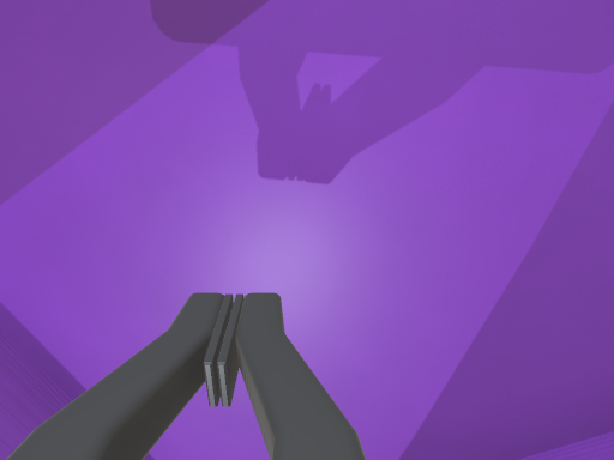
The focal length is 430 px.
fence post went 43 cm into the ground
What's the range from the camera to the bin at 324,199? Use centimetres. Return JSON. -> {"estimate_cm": 15}
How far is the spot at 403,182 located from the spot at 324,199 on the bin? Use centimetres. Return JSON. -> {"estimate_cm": 3}
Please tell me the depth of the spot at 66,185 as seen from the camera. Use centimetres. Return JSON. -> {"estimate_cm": 16}
